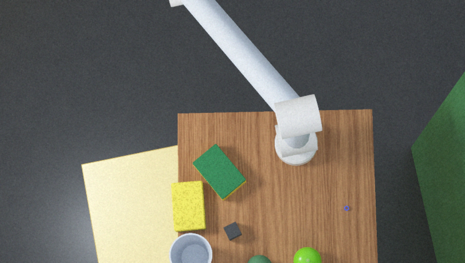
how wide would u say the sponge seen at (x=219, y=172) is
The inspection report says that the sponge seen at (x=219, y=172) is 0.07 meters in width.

0.07 meters

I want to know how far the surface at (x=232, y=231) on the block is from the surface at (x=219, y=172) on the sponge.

0.14 meters

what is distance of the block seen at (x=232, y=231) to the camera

2.35 meters

